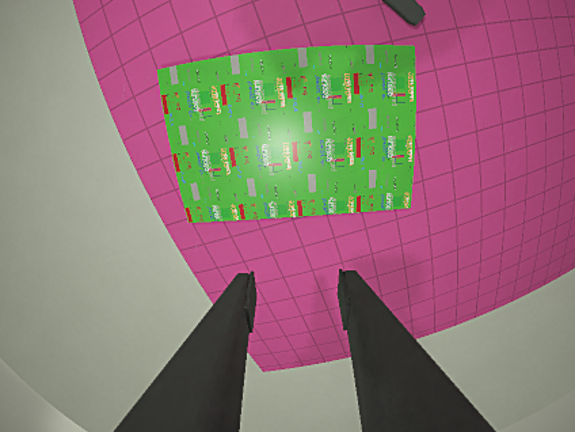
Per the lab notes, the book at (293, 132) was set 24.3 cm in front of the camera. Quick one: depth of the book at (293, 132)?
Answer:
24.3 cm.
